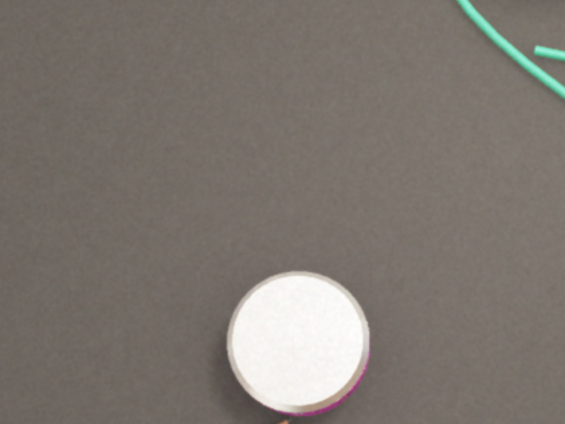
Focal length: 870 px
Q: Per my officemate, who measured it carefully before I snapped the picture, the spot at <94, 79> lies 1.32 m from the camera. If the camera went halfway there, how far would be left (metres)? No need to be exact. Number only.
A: 0.66
